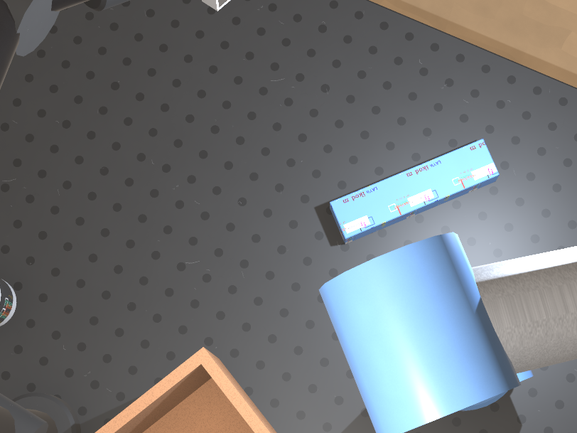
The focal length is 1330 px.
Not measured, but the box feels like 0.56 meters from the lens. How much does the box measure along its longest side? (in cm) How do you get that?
Depth: about 142.4 cm
Endpoints: (336, 223), (492, 158)
Apparent size = sqrt((492 - 336)^2 + (223 - 158)^2) = 169 px
True size = depth * apparent size / focal length = 142.4 * 169 / 1330 = 18.1 cm
